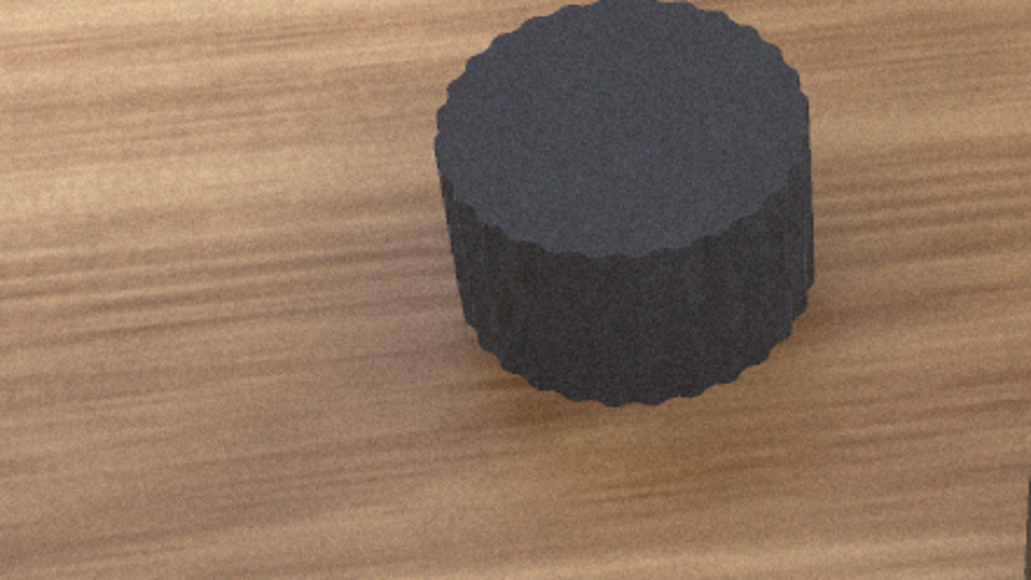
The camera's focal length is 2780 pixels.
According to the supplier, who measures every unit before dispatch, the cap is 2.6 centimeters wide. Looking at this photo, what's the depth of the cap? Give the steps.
Real size = 2.6 cm (given)
Edge pixels: (445, 209), (809, 195)
Size in pixels = sqrt((809 - 445)**2 + (209 - 195)**2) = 364 px
Distance = focal length * real size / size in pixels = 2780 * 2.6 / 364 = 19.9 cm
